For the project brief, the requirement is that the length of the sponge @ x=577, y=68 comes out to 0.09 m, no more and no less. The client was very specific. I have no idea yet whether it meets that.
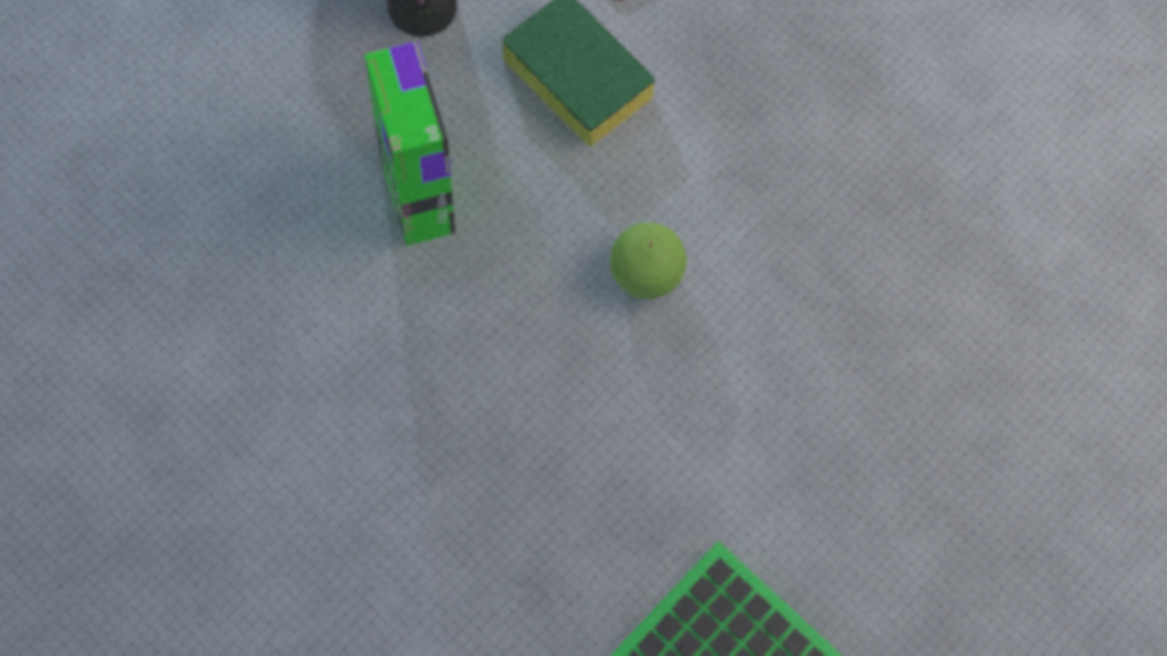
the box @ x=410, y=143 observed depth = 1.4 m.
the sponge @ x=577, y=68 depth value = 1.59 m.
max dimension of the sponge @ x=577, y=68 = 0.12 m.
